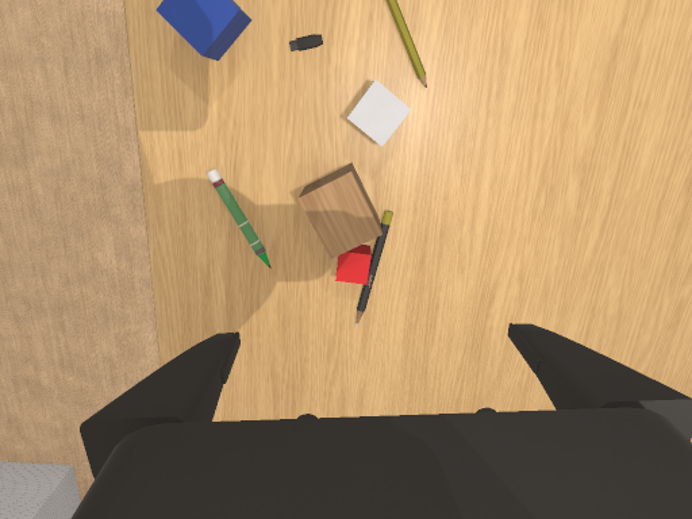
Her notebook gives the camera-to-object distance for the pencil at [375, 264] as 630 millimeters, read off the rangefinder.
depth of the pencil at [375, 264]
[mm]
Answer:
It's 630 millimeters away.
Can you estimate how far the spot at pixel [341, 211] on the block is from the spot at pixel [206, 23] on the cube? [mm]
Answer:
It comes to 252 millimeters.
